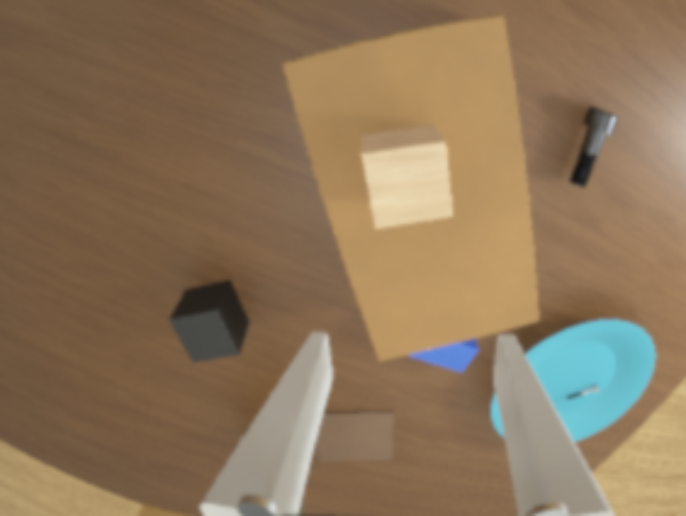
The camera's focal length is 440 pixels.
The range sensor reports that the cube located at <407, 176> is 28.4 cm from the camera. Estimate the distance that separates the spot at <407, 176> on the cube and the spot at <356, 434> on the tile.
About 48.2 cm.

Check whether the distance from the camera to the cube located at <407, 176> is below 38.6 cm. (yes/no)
Yes.

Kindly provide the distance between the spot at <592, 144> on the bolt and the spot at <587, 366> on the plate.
About 35 cm.

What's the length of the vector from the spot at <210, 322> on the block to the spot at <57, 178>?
About 26.2 cm.

